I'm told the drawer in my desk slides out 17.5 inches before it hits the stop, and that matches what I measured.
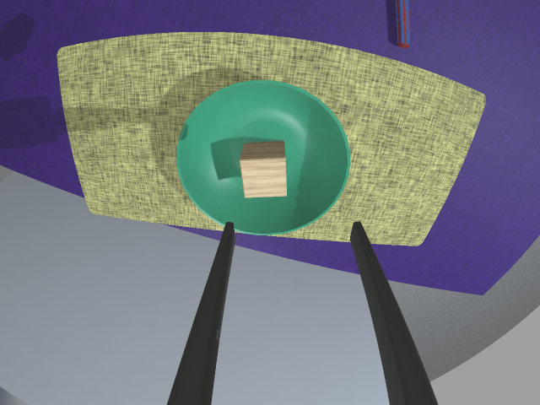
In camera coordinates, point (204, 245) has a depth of 32.5 inches.
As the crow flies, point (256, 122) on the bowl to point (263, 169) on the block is 2.2 inches.
